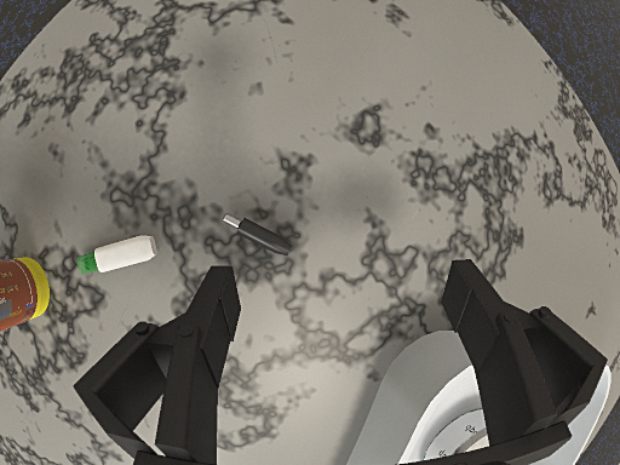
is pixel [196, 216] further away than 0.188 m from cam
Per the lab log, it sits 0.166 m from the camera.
no

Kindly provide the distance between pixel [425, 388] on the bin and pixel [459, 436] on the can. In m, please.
0.077

